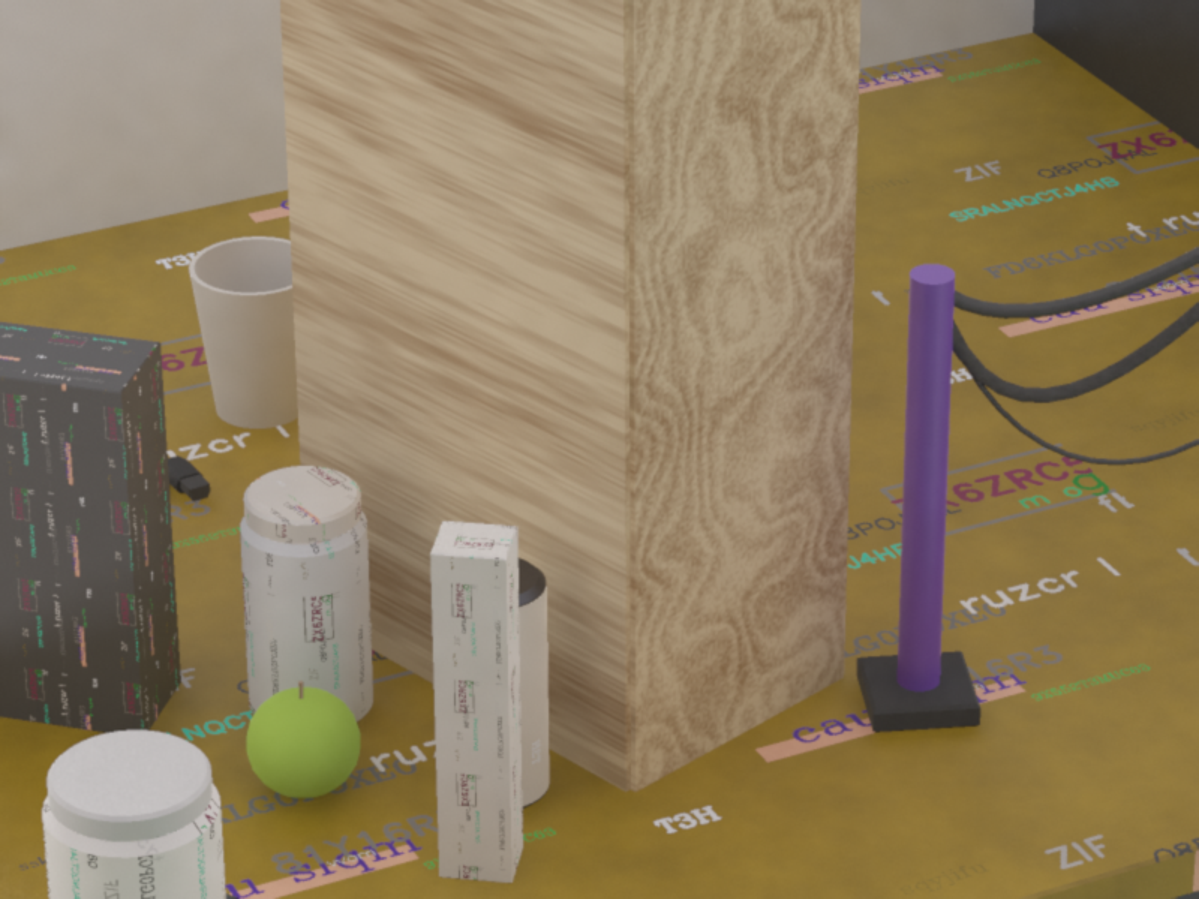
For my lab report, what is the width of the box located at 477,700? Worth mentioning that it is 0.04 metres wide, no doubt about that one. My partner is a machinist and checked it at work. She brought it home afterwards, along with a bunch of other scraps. You said it's 0.04 metres.
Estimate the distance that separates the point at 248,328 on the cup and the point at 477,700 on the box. I get 0.47 metres.
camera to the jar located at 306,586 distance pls The depth is 2.23 metres.
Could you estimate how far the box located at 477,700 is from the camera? Depth: 2.12 metres.
